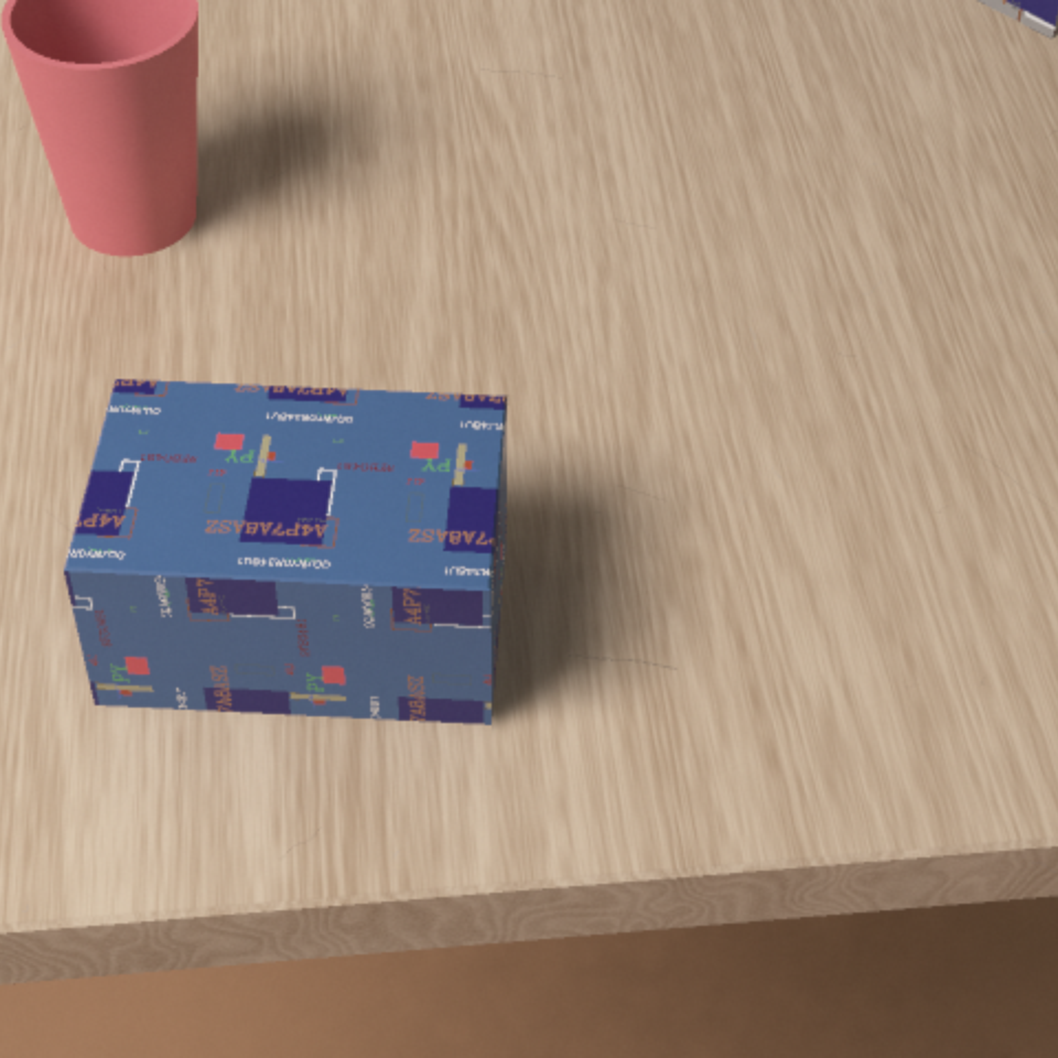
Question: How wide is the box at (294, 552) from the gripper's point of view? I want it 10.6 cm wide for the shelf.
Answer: Around 11.9 cm.

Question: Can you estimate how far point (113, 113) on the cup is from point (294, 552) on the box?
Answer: Around 20.3 cm.

